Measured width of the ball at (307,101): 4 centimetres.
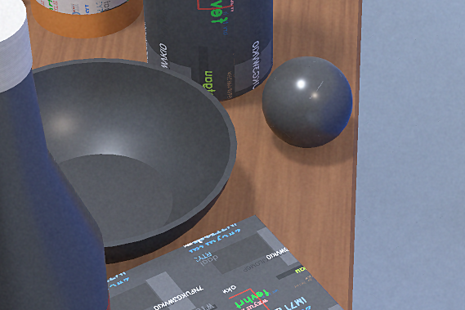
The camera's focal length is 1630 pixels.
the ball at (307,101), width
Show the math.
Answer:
Physical size ≈ 4.0 cm (your figure)
No estimate is needed, so the answer is 4.0 cm.
